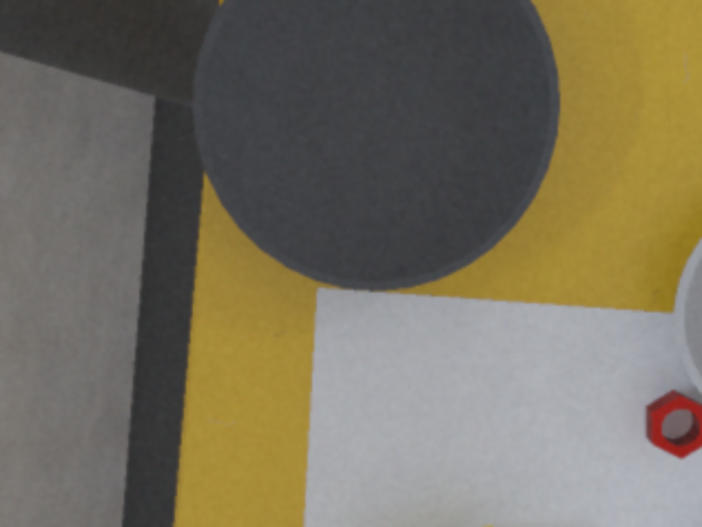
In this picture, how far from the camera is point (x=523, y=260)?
12.7 in
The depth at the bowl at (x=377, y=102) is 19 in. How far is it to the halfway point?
9.5 in
